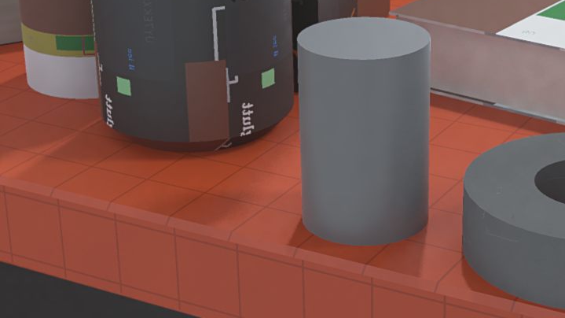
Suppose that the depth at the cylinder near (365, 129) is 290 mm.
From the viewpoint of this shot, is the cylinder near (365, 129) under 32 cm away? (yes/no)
Yes.
